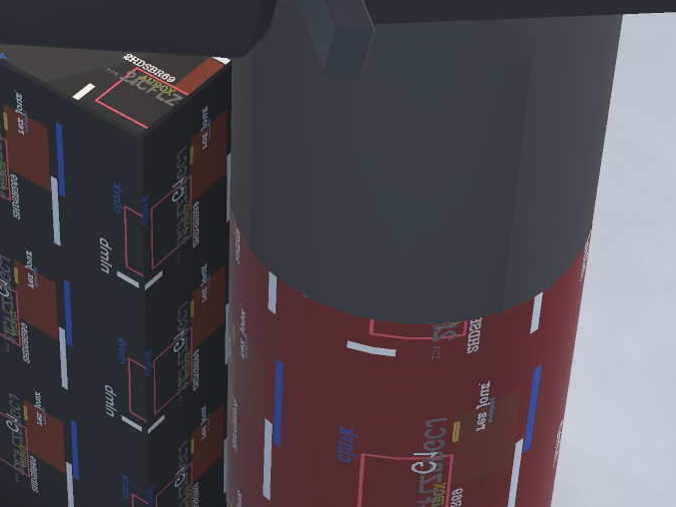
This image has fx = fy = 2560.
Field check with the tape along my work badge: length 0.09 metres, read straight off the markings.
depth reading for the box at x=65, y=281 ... 0.65 metres
